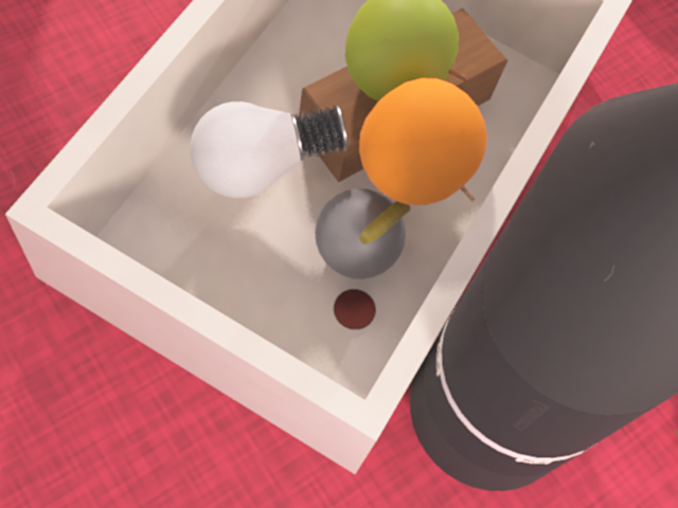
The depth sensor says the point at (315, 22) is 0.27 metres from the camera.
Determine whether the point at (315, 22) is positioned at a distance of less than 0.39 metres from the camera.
Yes
